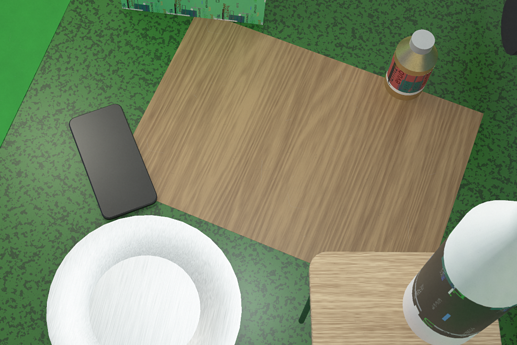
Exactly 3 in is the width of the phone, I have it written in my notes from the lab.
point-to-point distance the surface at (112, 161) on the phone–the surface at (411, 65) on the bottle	16.2 in
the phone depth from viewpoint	43.2 in
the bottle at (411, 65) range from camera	42.3 in
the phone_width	3 in
